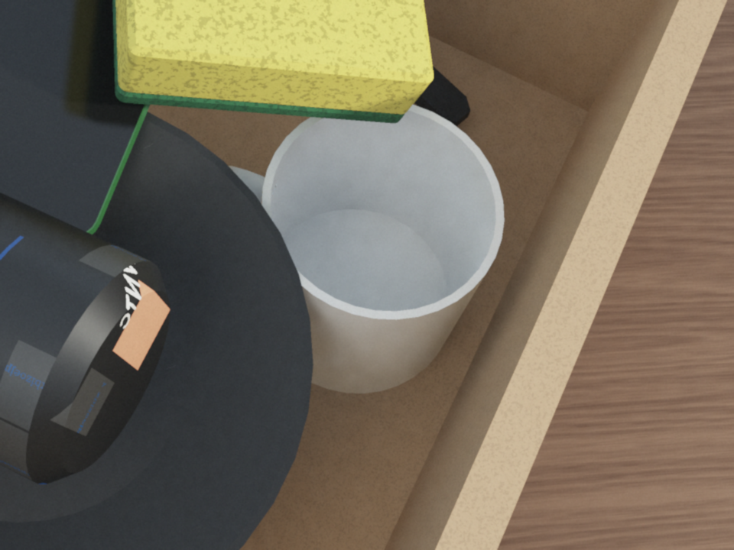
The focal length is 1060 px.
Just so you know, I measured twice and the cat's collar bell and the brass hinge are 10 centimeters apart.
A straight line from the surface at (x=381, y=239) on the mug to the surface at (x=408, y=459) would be 9.8 centimeters long.
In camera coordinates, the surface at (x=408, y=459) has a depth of 43.6 centimeters.
